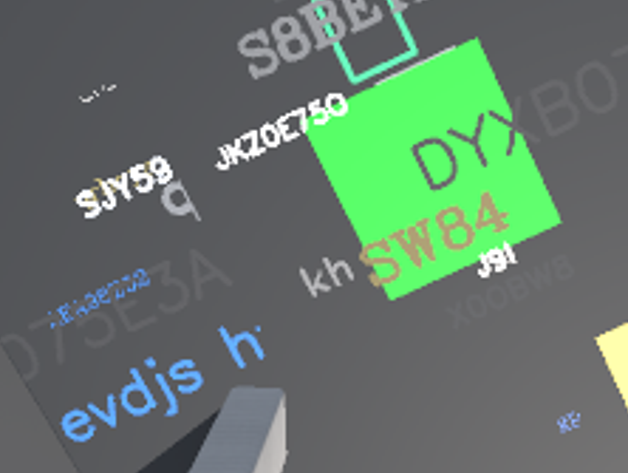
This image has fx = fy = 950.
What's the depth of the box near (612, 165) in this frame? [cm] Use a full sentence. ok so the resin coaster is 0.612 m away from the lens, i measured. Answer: The range from the camera to the box near (612, 165) is 16.7 cm.
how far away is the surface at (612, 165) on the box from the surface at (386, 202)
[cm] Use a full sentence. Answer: Measured in 3D, the distance from the surface at (612, 165) on the box to the surface at (386, 202) is 4.2 cm.
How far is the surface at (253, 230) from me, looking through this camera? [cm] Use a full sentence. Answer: The range from the camera to the surface at (253, 230) is 17.9 cm.
